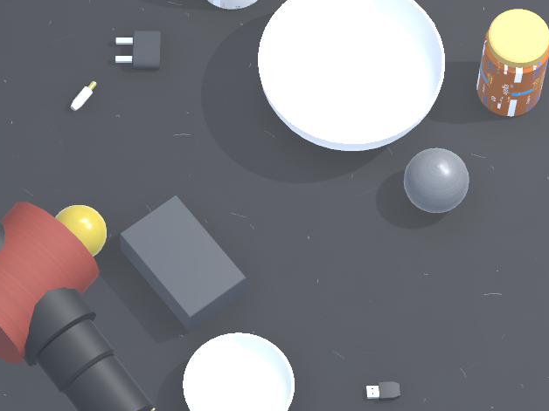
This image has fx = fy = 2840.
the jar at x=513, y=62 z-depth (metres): 2.87
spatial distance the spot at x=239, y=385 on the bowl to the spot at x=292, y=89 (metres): 0.33
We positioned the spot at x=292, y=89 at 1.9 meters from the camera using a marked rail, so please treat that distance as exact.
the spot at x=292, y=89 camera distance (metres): 1.9
